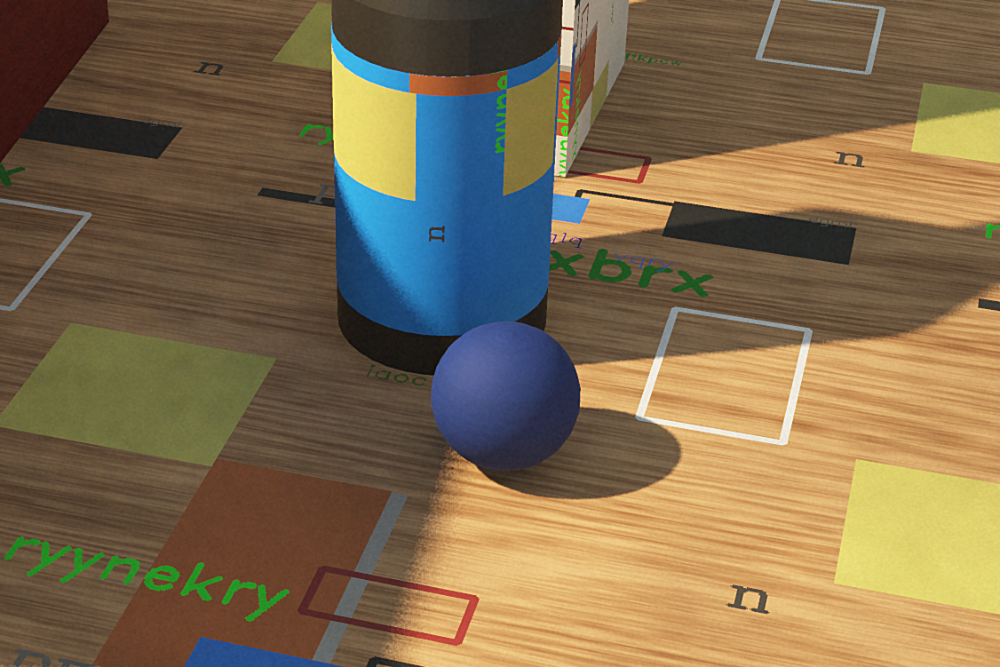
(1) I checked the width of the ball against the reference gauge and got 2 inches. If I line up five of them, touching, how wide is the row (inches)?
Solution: 10
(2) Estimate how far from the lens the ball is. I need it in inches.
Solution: 26.6
